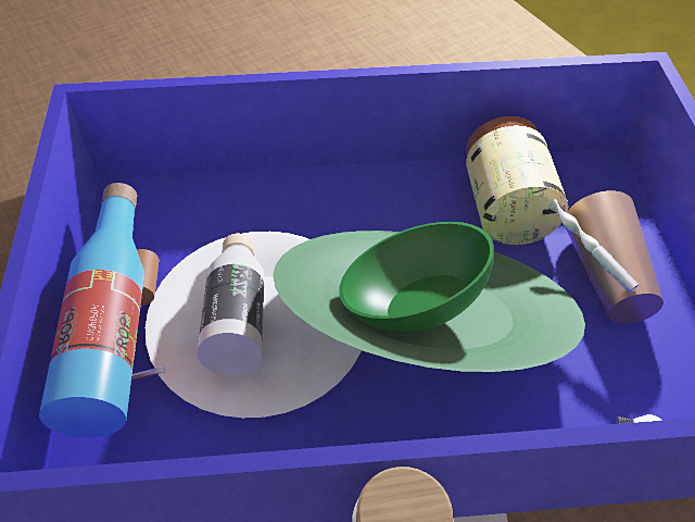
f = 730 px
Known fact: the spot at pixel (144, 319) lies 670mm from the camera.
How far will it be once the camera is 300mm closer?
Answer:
370mm.
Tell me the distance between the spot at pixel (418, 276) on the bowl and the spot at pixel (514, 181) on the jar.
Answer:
Around 139mm.
